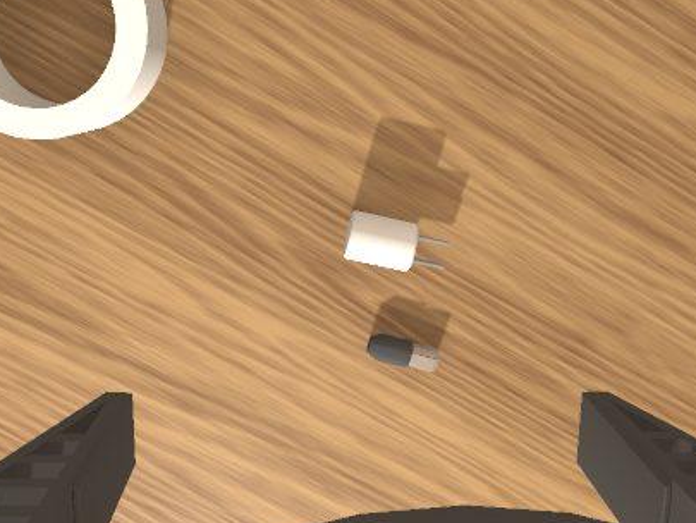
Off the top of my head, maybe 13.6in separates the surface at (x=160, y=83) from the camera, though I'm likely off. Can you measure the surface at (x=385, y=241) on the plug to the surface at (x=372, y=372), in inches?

3.4

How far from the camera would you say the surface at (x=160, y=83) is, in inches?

15.6

